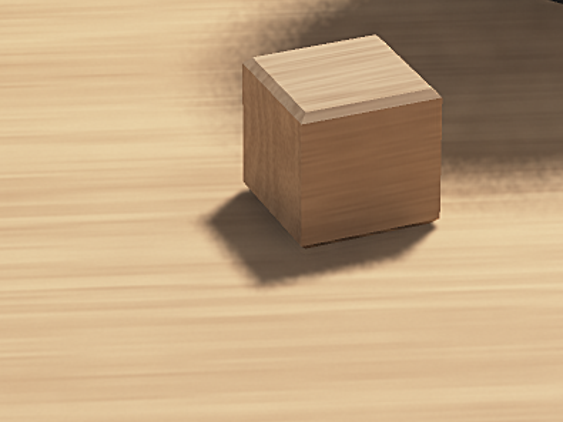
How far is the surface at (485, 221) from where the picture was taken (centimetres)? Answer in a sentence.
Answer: I'd say 53.2 cm.
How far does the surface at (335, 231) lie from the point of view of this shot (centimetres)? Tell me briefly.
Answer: Maybe 52.4 cm.
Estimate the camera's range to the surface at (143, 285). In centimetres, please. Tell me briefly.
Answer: 51.5 cm, roughly.
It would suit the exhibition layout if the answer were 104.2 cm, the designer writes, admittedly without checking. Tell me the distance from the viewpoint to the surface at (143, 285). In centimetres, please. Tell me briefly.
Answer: Maybe 51.5 cm.
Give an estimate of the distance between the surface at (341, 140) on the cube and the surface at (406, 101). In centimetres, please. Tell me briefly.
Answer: Roughly 1.1 cm.
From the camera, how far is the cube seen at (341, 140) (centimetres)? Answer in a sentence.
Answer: The depth is 51.8 cm.
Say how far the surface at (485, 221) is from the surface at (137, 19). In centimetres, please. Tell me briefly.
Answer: About 8.8 cm.
